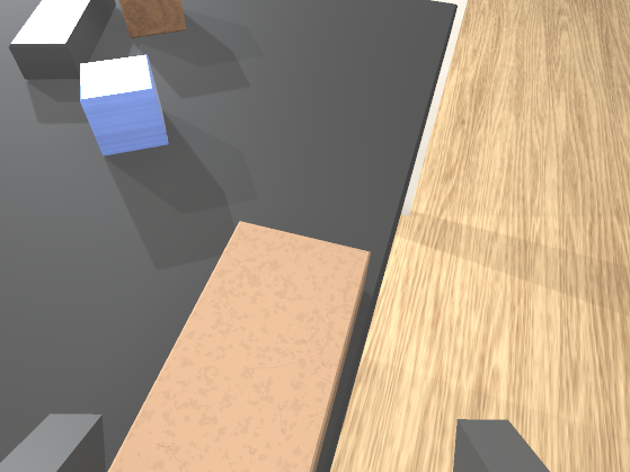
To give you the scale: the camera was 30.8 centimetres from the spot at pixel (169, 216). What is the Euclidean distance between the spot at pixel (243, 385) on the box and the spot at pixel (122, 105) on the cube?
22.4 centimetres
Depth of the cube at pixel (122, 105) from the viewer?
32 centimetres
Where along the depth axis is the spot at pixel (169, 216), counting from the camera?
30.8 centimetres
